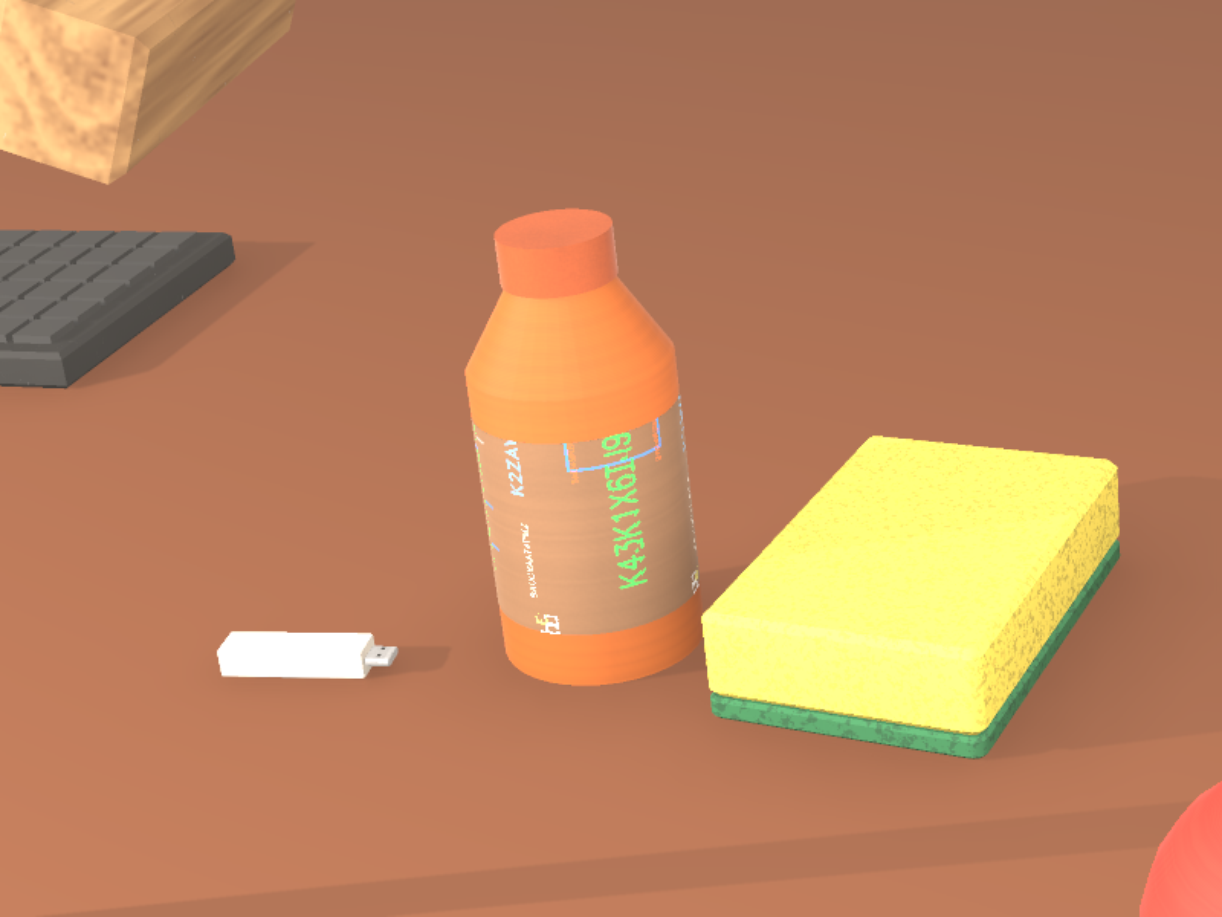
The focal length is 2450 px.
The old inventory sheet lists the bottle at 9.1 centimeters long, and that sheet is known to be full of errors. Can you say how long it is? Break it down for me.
Depth ~ 62.8 cm
Opposite edges: (551, 211), (610, 681)
Span in pixels = sqrt((610 - 551)**2 + (681 - 211)**2) = 474 px
Real span = depth * span in pixels / focal length = 62.8 * 474 / 2450 = 12.1 cm
